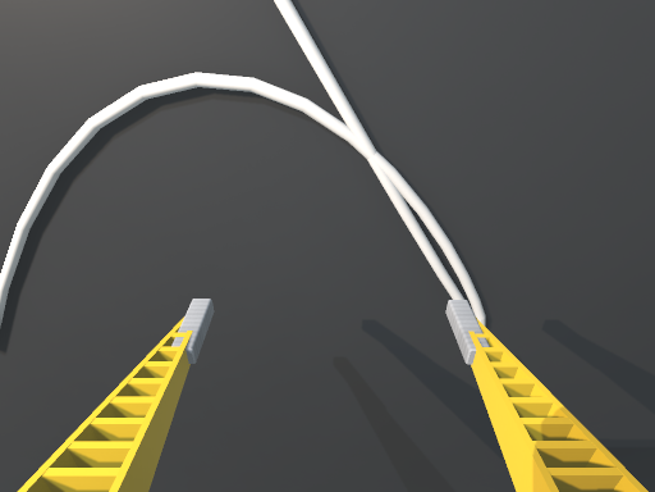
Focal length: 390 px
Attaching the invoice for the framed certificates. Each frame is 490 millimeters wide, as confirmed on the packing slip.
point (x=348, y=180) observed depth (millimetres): 185
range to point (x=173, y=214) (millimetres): 197
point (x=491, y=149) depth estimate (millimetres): 176
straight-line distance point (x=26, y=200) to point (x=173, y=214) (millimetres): 72
